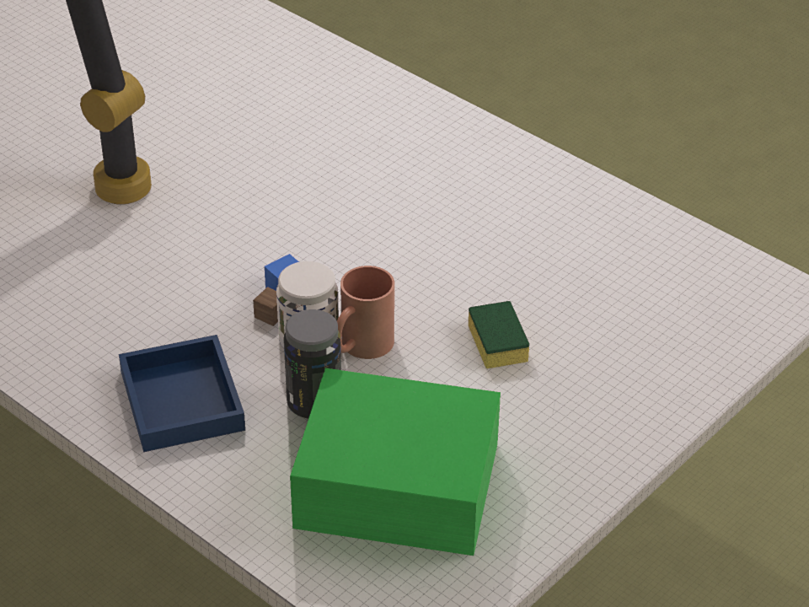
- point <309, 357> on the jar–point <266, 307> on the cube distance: 0.21 meters
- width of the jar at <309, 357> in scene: 0.07 meters
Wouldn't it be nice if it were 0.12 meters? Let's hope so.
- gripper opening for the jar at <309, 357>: 0.07 meters
